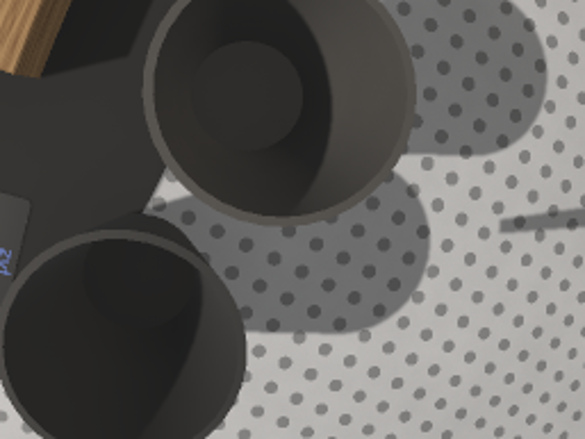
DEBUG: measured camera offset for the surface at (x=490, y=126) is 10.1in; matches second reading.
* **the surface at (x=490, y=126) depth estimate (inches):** 10.1
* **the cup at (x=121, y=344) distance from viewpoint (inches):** 9
